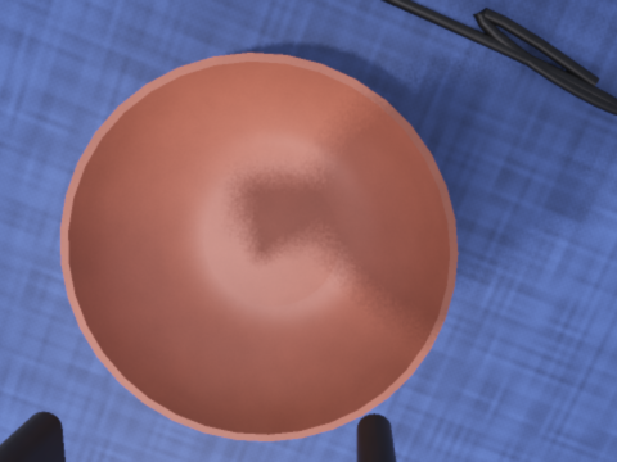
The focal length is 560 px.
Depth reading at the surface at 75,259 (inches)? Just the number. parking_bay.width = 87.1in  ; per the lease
8.7
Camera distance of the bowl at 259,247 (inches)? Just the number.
10
